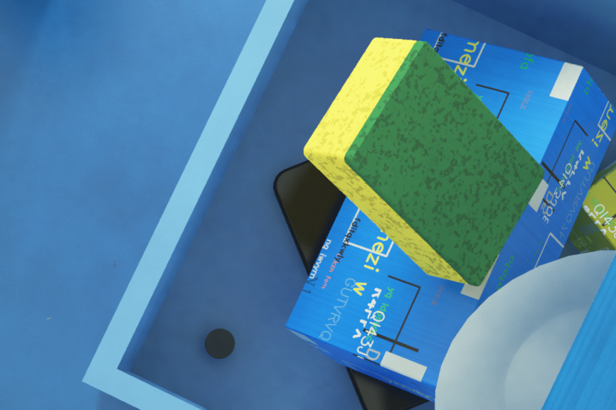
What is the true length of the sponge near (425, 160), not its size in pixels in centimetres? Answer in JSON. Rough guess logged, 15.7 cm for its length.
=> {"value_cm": 11.3}
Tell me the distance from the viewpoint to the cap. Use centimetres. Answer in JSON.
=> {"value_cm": 93.9}
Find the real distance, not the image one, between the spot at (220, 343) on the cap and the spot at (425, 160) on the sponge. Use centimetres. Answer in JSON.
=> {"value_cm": 21.2}
